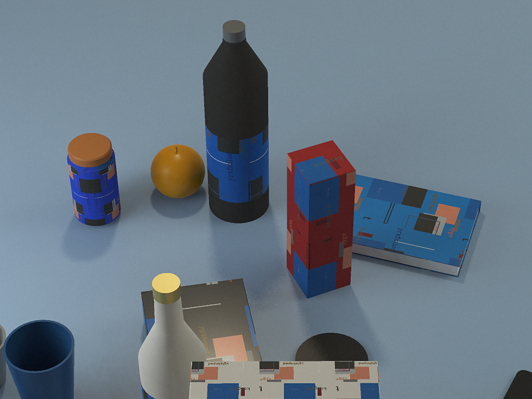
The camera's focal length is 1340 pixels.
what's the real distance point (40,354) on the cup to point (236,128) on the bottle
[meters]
0.4 meters

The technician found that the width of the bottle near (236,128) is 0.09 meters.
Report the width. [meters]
0.09 meters

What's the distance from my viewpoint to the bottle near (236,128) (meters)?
1.89 meters from the camera.

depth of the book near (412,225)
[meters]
1.98 meters.

